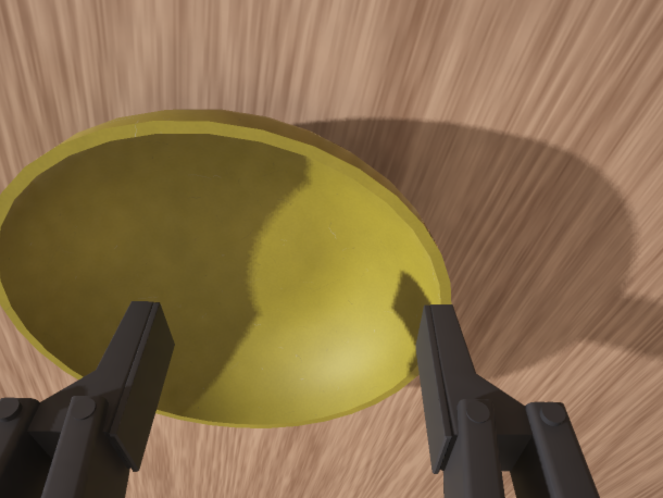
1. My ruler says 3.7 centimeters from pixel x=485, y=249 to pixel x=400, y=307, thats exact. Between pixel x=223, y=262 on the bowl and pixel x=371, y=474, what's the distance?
In the real scene, pixel x=223, y=262 on the bowl and pixel x=371, y=474 are separated by 19.3 centimeters, point to point.
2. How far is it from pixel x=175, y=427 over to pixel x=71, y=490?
Measured in 3D, the distance from pixel x=175, y=427 to pixel x=71, y=490 is 19.4 centimeters.
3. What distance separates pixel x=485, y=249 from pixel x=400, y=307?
Going straight from pixel x=485, y=249 to pixel x=400, y=307 covers 3.7 centimeters.
